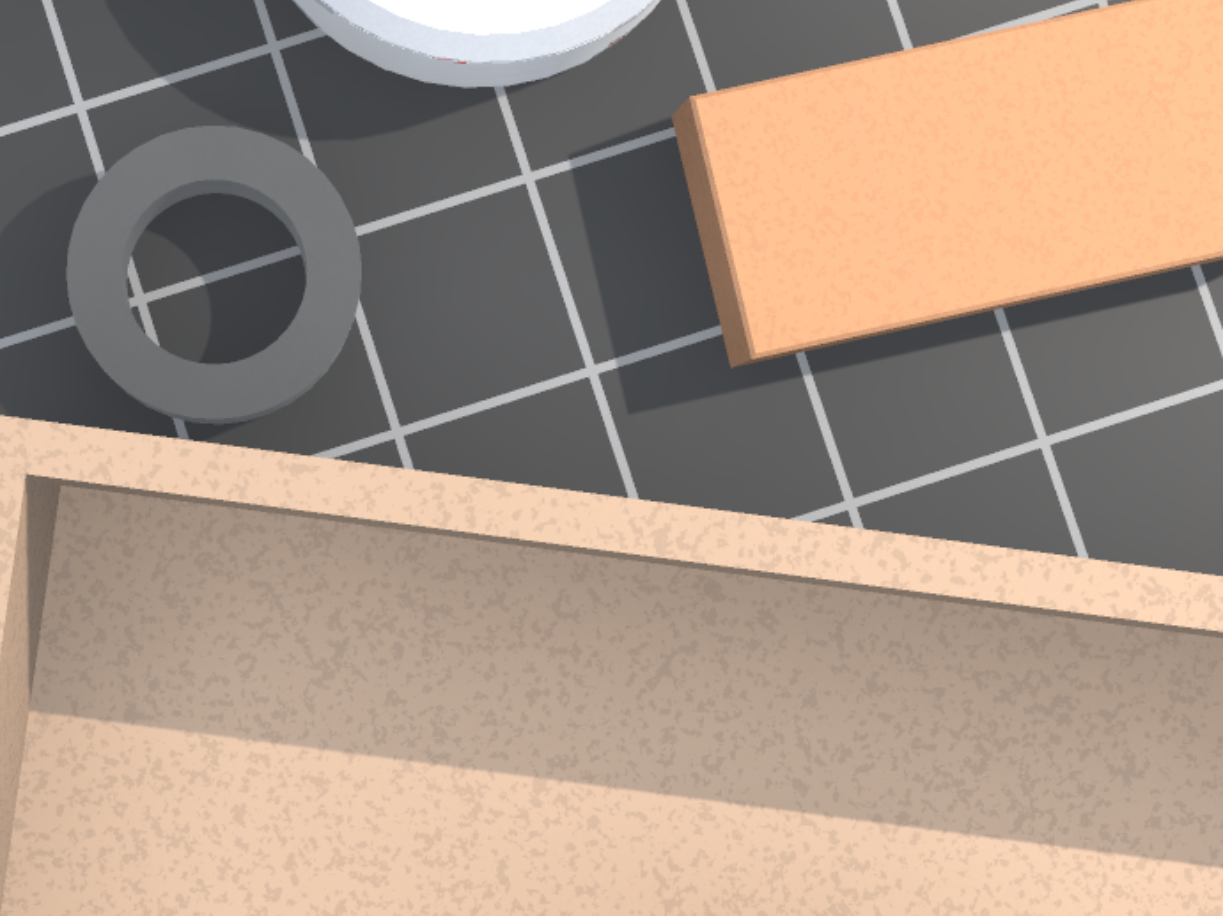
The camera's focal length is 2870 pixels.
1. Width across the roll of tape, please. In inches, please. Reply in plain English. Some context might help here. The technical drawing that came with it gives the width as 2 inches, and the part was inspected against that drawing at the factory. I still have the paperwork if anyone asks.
The roll of tape has a width of 2 inches.
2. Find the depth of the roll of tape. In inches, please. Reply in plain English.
Measured from the camera, the roll of tape is 19.4 inches away.
